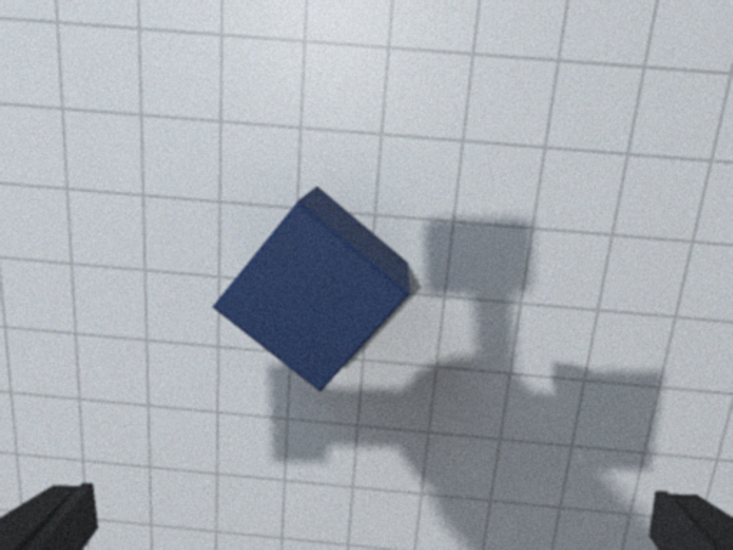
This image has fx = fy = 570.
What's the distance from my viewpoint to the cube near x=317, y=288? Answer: Around 18.4 cm
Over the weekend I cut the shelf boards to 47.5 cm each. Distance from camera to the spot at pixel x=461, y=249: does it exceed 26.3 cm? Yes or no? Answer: No
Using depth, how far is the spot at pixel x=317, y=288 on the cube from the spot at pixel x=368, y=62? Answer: Around 8.8 cm
